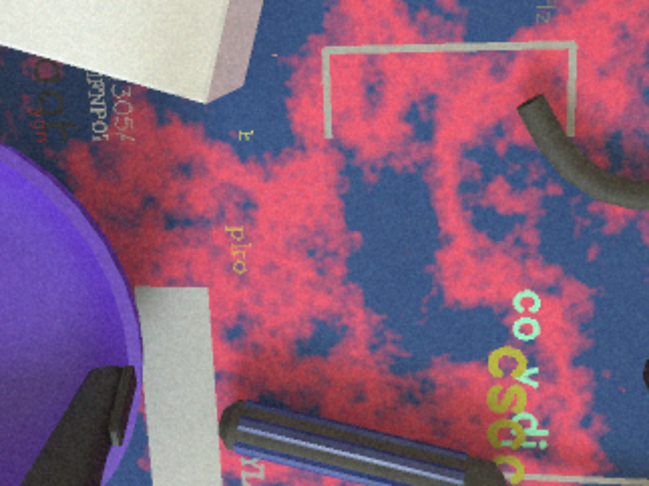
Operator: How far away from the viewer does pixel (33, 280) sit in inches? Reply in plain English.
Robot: Close to 8.4 inches.
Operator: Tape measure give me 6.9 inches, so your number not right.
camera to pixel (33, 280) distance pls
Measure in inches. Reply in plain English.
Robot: 6.9 inches from the camera.
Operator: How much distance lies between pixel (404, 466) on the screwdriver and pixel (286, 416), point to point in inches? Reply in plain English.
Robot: 1 inch
